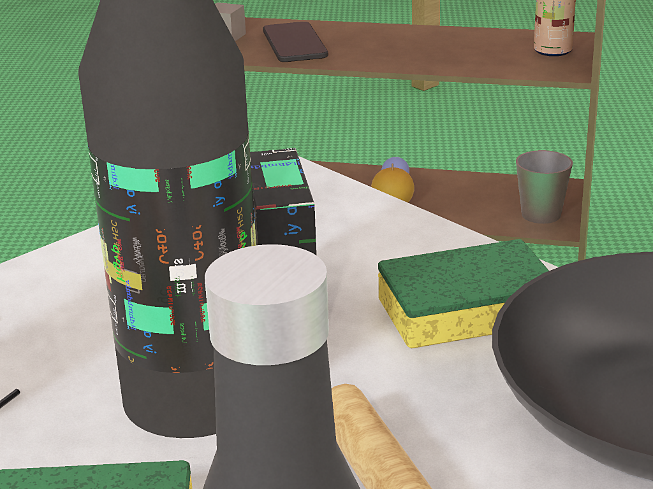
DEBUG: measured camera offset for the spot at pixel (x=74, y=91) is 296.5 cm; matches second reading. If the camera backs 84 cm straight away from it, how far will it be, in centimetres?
380.5
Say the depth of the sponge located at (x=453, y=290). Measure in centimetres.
69.4
